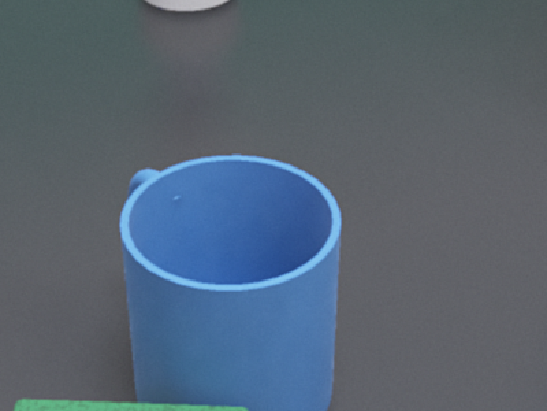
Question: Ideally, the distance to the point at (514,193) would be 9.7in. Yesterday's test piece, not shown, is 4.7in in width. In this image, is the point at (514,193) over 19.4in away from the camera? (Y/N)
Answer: Y

